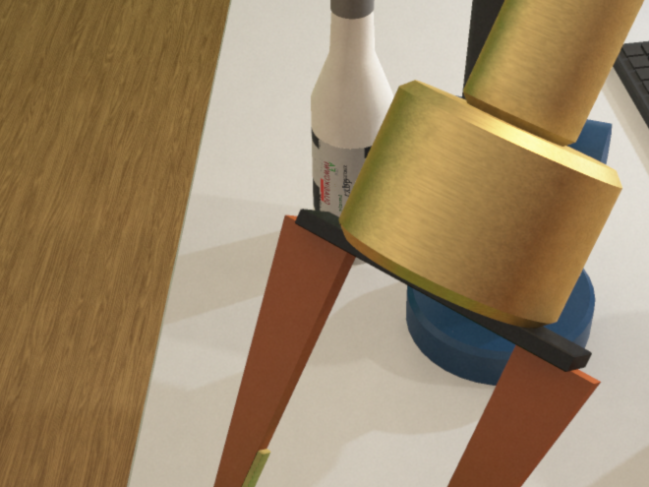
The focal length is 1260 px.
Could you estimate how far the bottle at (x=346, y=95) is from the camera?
88.2 centimetres
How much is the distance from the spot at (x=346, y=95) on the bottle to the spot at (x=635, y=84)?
36.3 centimetres
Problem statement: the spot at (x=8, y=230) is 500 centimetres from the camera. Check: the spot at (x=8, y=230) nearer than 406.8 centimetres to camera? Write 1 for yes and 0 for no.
0
